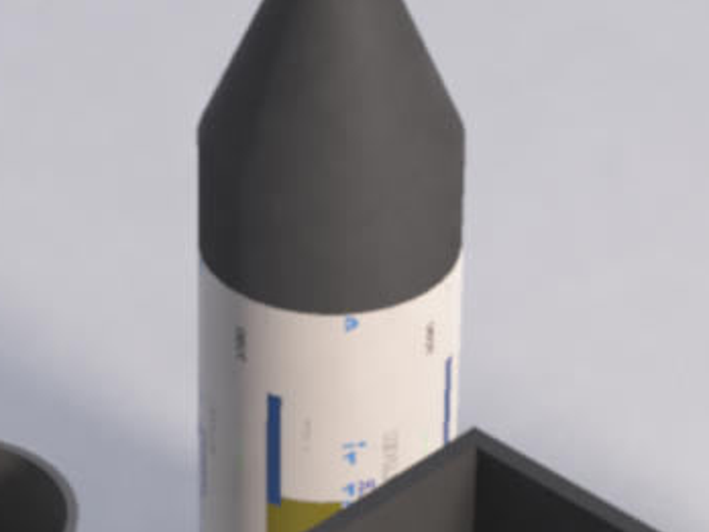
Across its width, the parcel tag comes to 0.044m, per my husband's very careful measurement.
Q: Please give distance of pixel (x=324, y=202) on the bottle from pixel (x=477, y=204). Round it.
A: 0.3m or so.
